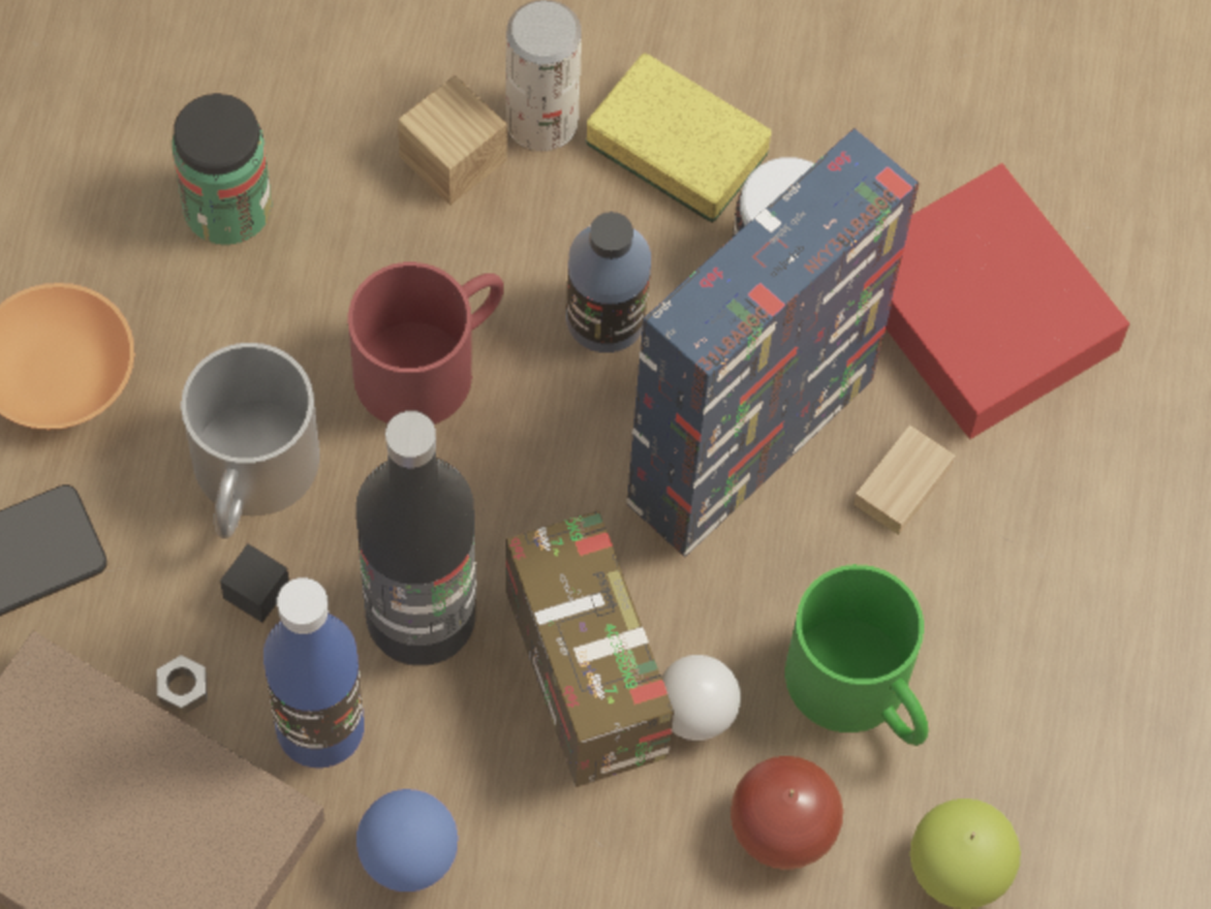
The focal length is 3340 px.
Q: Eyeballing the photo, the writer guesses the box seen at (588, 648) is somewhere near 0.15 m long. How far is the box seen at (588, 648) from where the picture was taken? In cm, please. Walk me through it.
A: Real size: about 17.0 cm
Endpoints: (545, 527), (631, 768)
Size in pixels = sqrt((631 - 545)^2 + (768 - 527)^2) = 256 px
Distance = focal length * real size / size in pixels = 3340 * 17.0 / 256 = 221.8 cm
